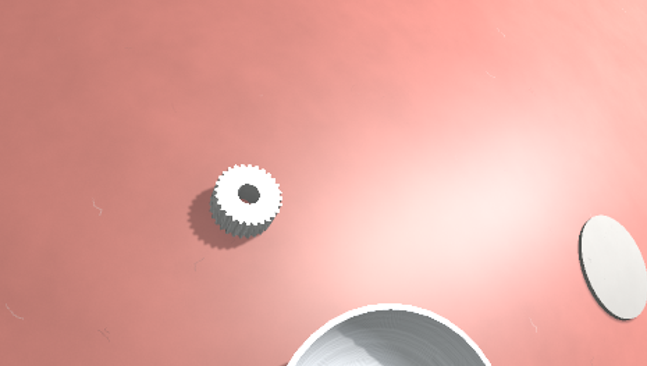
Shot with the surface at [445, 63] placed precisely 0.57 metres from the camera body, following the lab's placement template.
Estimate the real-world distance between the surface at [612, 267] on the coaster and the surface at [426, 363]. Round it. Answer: 0.28 metres.
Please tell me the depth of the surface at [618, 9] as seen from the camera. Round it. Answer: 0.88 metres.
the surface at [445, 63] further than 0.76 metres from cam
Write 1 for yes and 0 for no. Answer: 0
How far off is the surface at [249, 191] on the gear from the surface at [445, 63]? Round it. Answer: 0.3 metres.
